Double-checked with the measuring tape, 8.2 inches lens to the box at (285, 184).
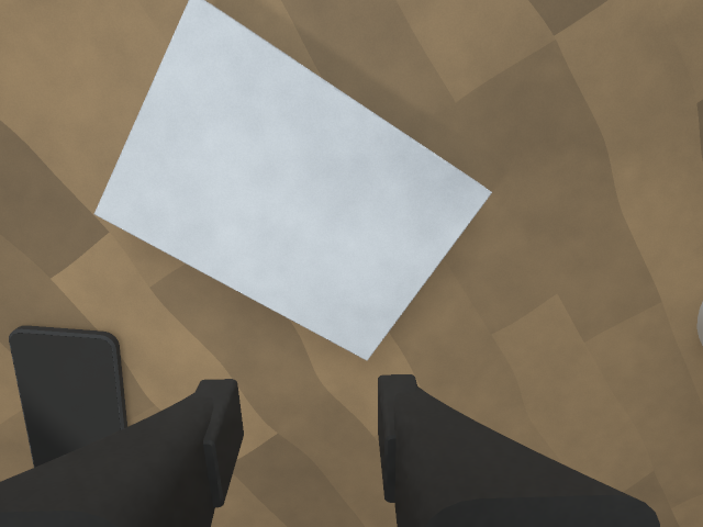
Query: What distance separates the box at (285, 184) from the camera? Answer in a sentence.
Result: The camera sees the box at (285, 184) at a depth of 8.2 inches.
